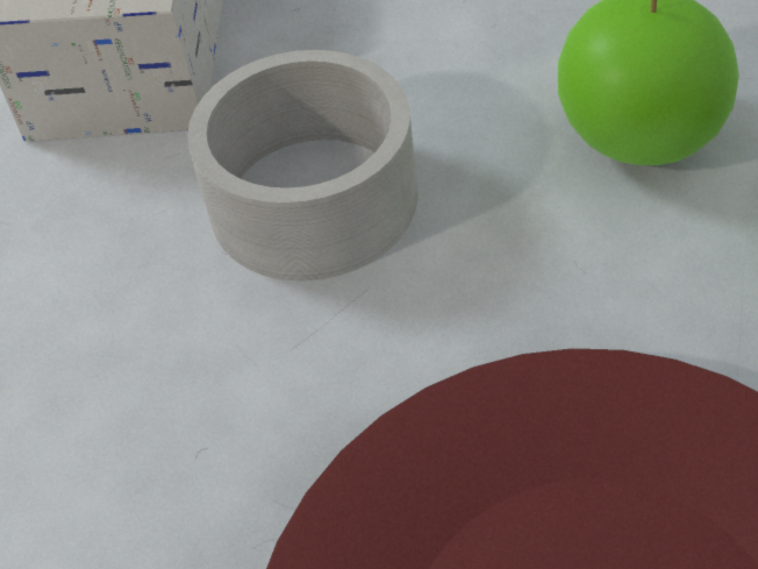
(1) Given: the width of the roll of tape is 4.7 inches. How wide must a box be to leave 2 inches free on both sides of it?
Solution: It works out to 8.7 inches.
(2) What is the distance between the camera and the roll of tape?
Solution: It's 28.1 inches away.
